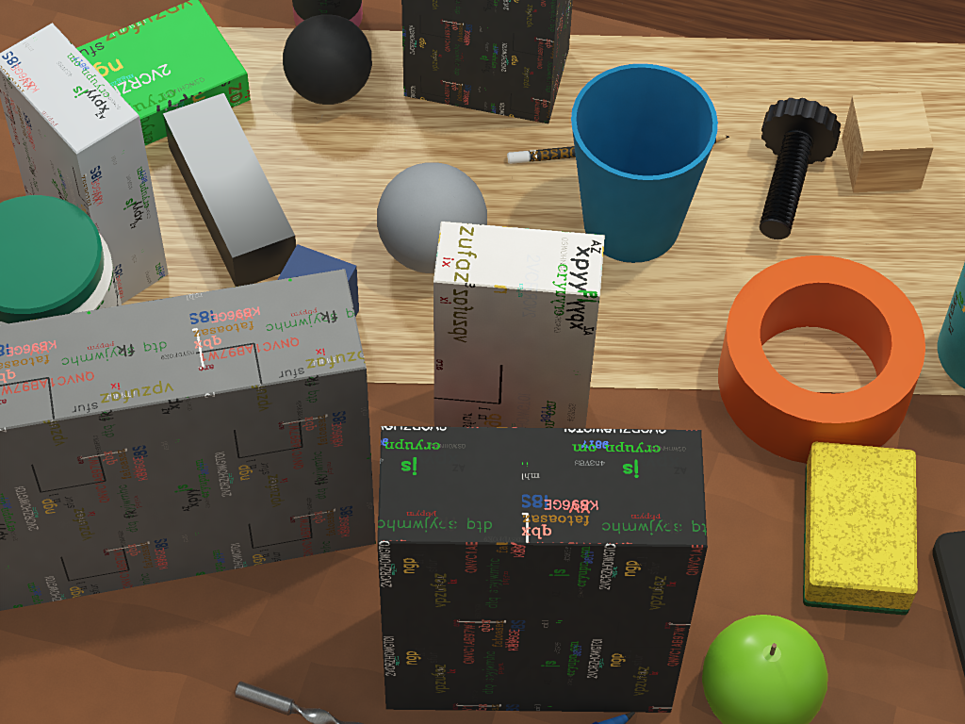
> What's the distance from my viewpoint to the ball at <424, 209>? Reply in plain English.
The camera is separated from the ball at <424, 209> by 132 cm.
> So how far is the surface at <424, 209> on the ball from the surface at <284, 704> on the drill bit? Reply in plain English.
Going straight from the surface at <424, 209> on the ball to the surface at <284, 704> on the drill bit covers 30 cm.
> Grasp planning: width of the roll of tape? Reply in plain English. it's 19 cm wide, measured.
Edge to edge, the roll of tape spans 19 cm.
